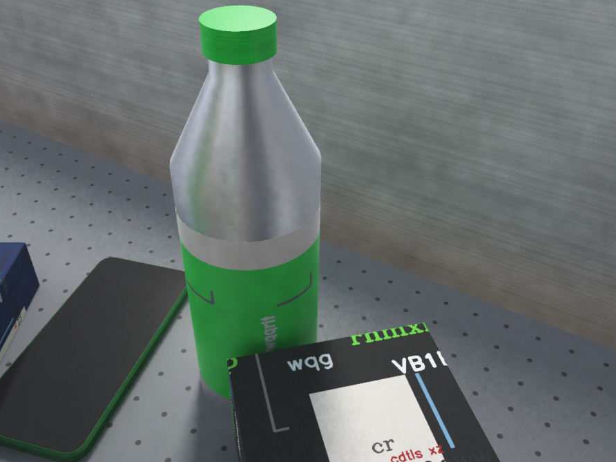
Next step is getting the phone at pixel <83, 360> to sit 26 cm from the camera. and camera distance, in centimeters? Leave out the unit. 36.3
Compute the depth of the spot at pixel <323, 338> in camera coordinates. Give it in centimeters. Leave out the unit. 38.9
